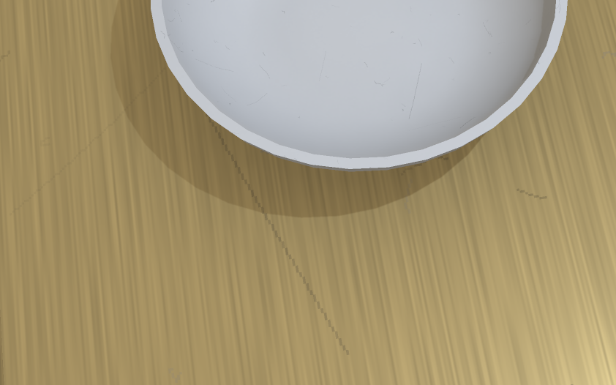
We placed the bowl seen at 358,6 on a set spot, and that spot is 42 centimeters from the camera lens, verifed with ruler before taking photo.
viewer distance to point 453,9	41.9 centimeters.
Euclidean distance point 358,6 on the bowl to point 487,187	6.5 centimeters.
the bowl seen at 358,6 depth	42 centimeters.
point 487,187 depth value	39.8 centimeters.
